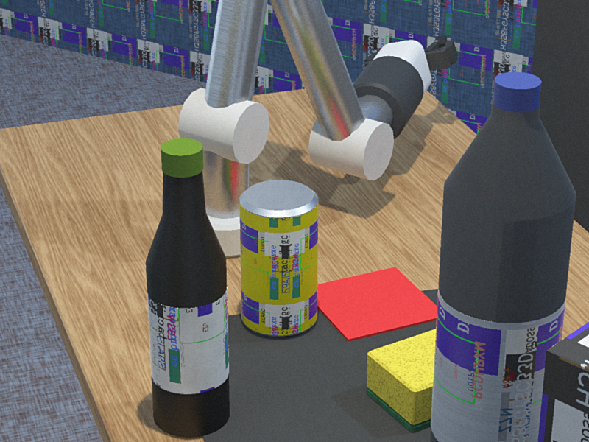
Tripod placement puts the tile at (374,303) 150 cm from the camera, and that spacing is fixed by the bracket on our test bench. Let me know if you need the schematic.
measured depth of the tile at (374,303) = 150 cm.
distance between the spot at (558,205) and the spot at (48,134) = 95 cm.
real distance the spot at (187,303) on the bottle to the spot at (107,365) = 20.5 cm.
